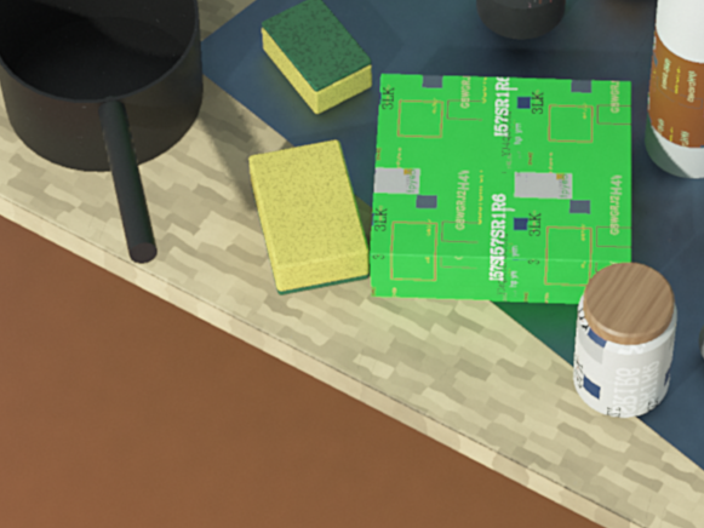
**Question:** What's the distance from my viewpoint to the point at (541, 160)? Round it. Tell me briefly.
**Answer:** Depth: 2.3 meters.

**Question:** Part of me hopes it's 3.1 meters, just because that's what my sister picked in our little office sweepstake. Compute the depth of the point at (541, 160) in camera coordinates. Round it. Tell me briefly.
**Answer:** Looks like 2.3 meters.

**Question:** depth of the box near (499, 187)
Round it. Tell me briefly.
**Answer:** Roughly 2.3 meters from the viewpoint.

